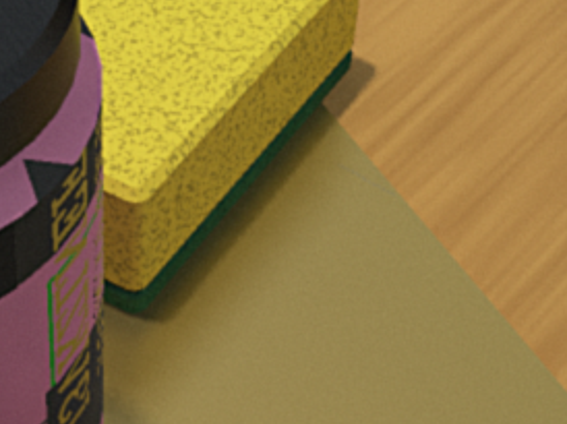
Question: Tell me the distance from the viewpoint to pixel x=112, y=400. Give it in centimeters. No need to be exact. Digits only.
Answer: 33

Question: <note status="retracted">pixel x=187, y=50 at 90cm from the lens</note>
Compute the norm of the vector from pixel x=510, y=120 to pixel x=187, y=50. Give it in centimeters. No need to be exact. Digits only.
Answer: 9

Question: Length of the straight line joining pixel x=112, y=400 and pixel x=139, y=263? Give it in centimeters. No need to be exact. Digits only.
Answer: 3

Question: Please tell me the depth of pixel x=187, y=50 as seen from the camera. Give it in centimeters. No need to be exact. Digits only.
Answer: 35

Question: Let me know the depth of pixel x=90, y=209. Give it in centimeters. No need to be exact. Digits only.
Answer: 24

